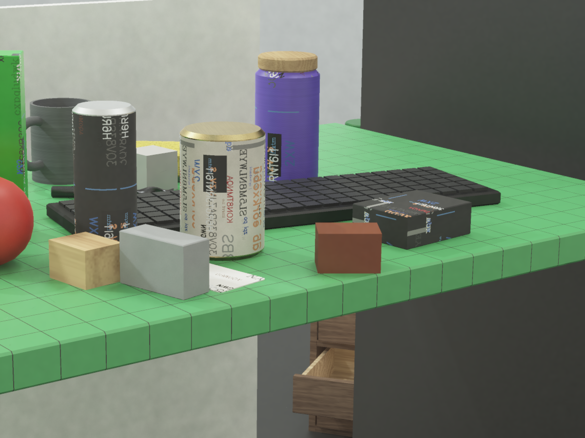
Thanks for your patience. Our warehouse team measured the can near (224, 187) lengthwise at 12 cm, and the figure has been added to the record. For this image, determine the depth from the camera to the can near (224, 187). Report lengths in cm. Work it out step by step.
Actual size ≈ 12.0 cm (from the question)
Opposite edges: (222, 121), (222, 260)
Size in pixels = 260 - 121 = 139 px
Focal length ≈ 1430 px
Distance from the camera = focal length × actual size / size in pixels = 1430 × 12.0 / 139 = 123.5 cm
